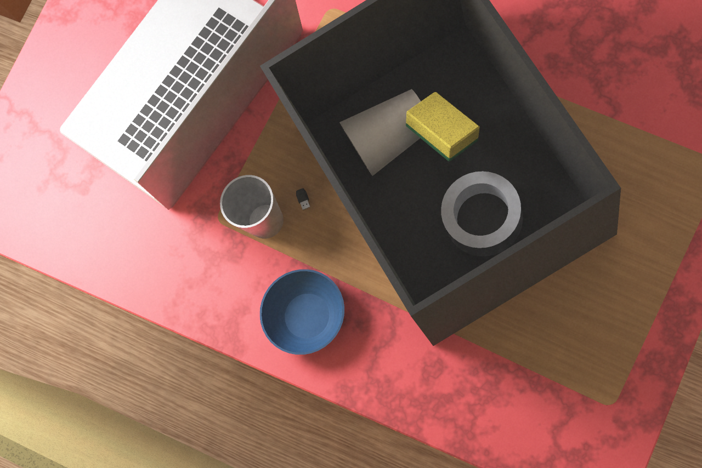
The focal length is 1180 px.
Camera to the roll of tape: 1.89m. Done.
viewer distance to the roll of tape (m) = 1.89
